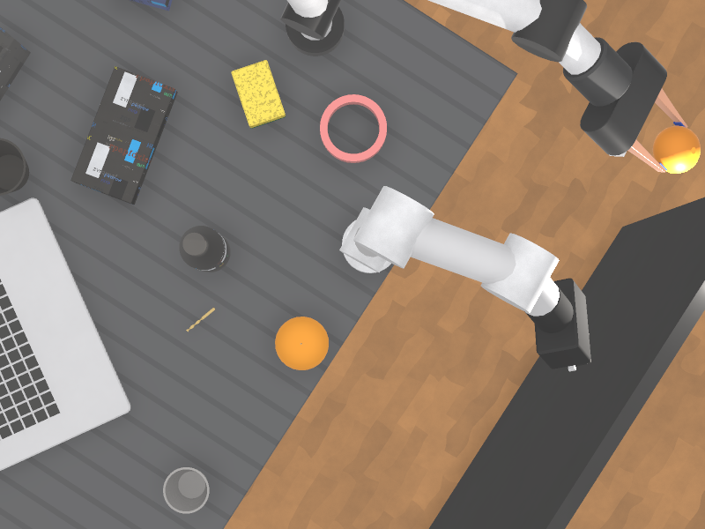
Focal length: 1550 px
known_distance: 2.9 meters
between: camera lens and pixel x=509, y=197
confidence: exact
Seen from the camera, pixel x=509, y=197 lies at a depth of 2.9 meters.
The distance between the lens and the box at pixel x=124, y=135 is 2.12 meters.
